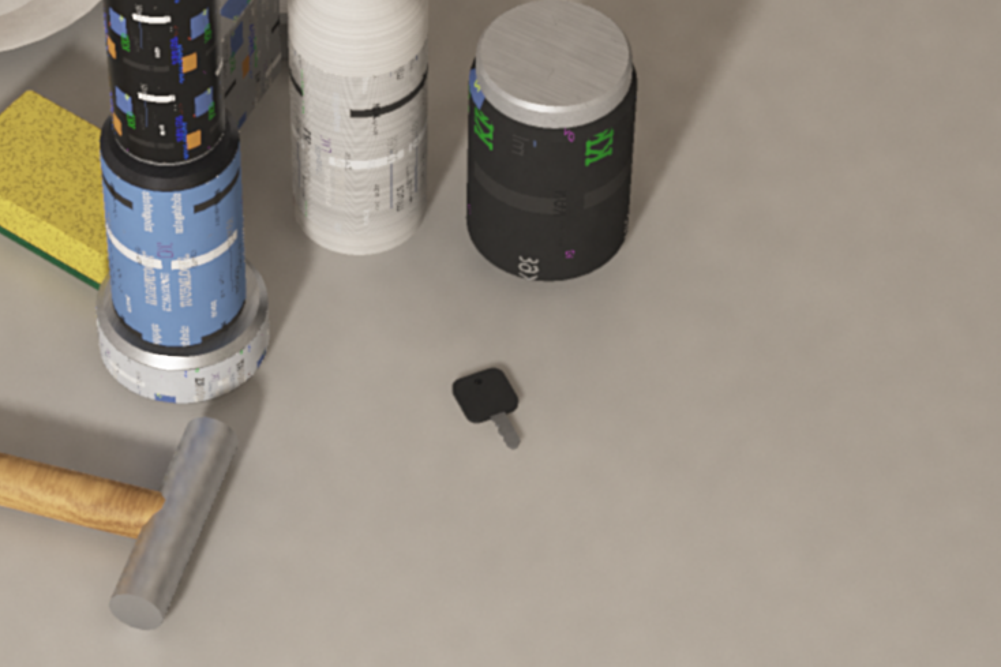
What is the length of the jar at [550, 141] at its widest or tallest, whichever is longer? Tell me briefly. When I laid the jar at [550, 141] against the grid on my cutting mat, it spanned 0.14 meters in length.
The span of the jar at [550, 141] along its longest direction is 0.14 meters.
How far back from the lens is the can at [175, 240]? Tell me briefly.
The z-distance from the camera to the can at [175, 240] is 1.77 meters.
